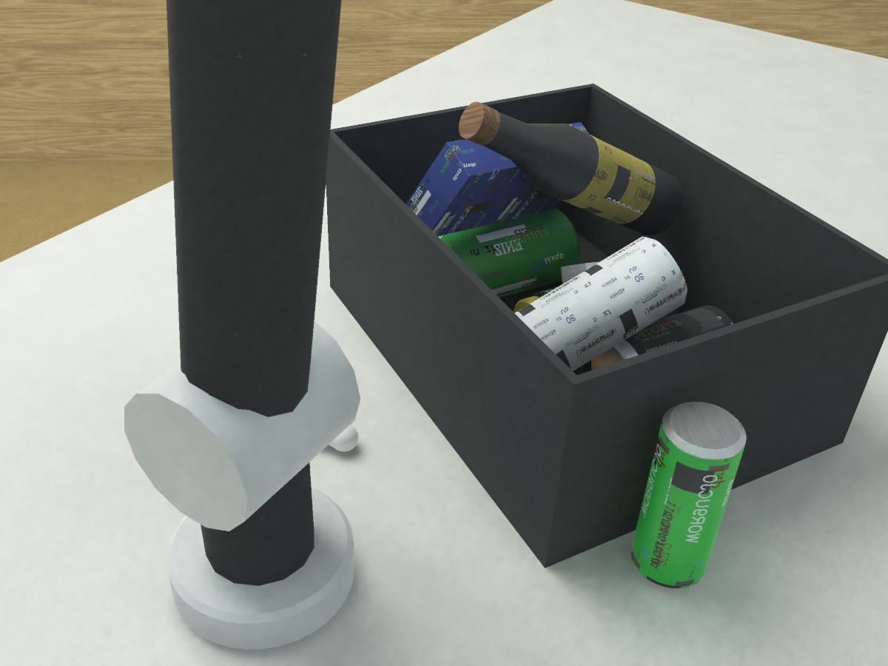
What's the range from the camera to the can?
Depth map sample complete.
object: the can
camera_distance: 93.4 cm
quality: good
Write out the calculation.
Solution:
Depth = 93.4 cm (from the question)
There's nothing to calculate: the depth is 93.4 cm.
